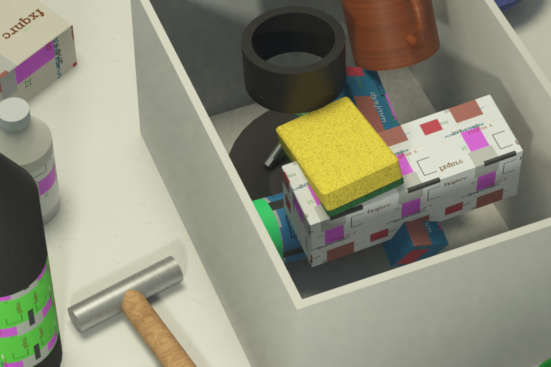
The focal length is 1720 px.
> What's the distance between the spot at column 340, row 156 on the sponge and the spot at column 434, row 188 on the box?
0.09 meters
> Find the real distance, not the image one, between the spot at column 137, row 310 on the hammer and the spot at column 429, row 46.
0.37 meters
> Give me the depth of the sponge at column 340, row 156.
1.51 meters
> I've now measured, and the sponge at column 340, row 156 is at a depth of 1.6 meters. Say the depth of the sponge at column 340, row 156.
1.6 meters
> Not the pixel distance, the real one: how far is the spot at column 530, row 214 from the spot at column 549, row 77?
0.26 meters
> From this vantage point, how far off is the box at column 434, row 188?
1.61 meters
